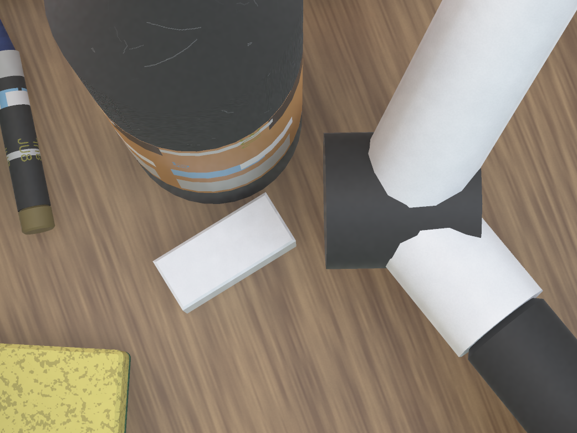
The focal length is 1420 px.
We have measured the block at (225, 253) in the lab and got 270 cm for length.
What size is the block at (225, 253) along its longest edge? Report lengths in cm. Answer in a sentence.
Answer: About 6.2 cm, going by the photo. Is 270 cm a typo?
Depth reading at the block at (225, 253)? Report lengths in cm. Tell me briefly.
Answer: 67.2 cm.
